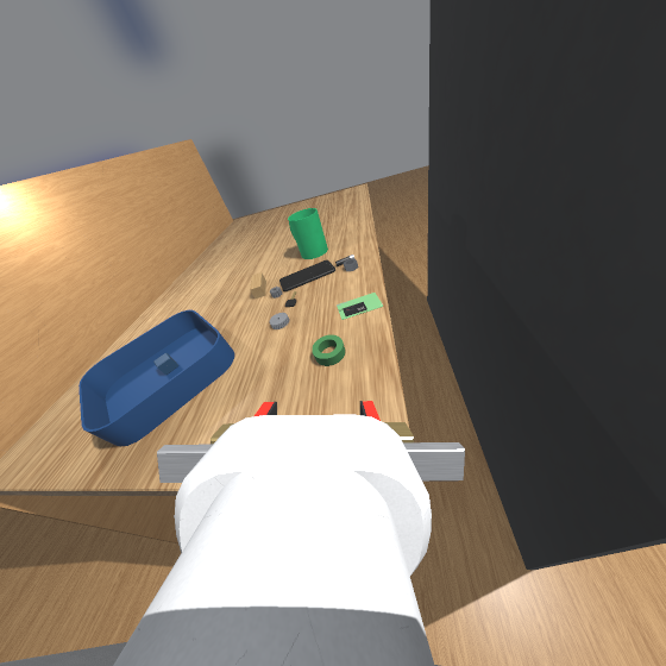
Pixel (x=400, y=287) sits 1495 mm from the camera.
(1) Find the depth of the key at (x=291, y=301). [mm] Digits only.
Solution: 468
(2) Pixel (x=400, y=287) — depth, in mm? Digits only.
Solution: 1495
